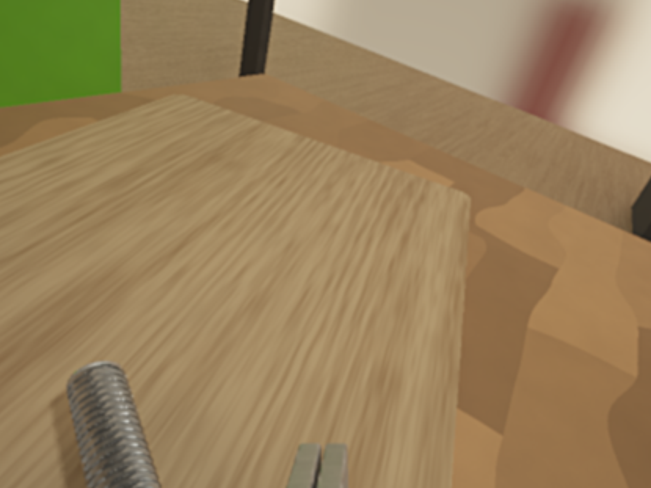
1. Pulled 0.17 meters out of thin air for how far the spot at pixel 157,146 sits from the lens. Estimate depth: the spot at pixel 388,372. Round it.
0.2 meters
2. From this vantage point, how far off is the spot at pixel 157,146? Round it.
0.33 meters
